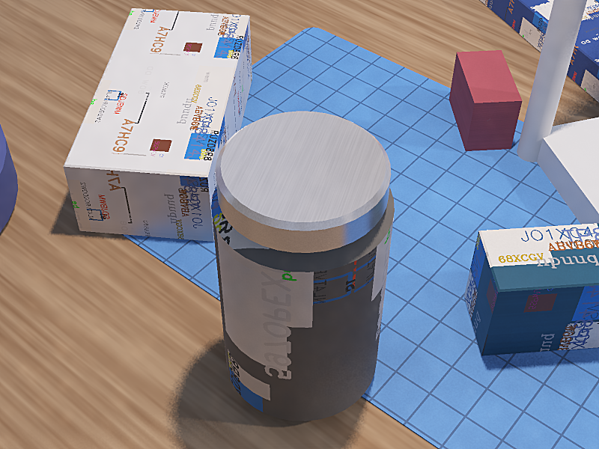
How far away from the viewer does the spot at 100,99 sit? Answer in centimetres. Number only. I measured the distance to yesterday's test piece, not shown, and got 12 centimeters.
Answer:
45.8
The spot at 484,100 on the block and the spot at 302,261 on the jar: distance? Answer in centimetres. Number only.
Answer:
21.9
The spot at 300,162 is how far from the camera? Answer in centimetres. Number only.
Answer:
31.1
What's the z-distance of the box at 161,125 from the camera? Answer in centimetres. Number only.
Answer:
44.3
